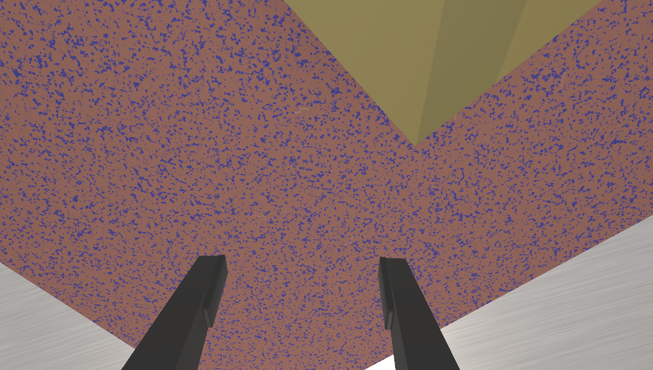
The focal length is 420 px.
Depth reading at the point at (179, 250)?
Close to 0.2 m.

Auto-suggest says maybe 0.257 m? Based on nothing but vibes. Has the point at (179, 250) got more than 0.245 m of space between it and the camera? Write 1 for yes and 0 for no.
0

